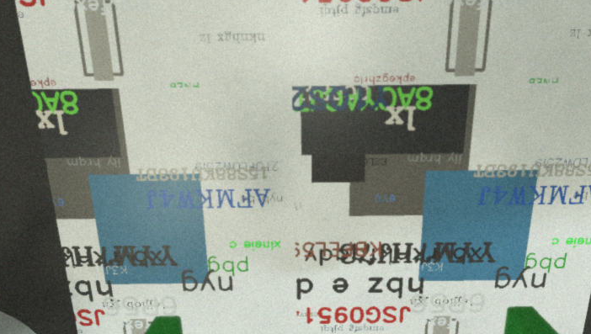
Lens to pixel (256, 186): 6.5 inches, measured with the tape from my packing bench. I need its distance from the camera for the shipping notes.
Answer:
That's 6.5 inches.
